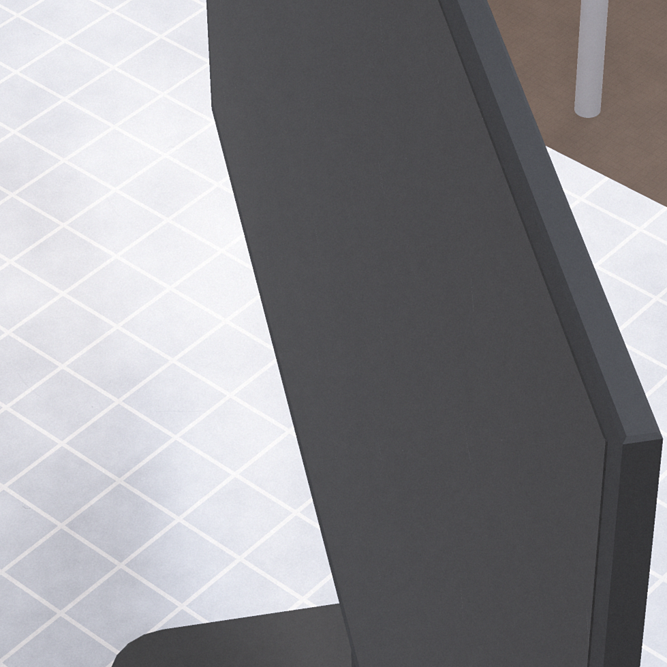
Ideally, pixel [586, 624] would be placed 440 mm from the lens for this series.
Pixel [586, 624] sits 569 mm from the camera.
